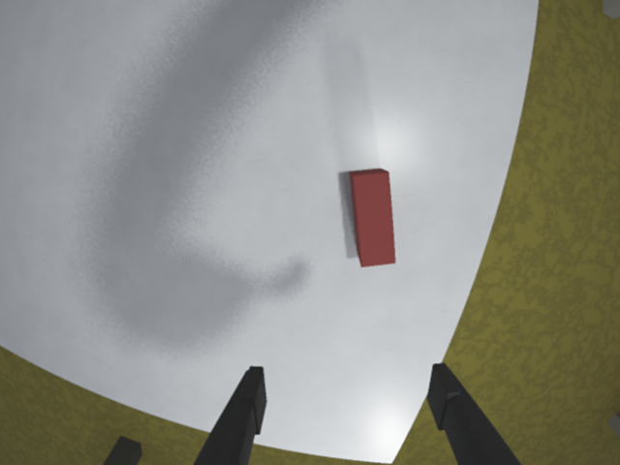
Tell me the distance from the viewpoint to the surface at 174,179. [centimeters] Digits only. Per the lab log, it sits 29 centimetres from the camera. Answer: 29
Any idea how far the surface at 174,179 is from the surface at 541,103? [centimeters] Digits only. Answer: 103.7
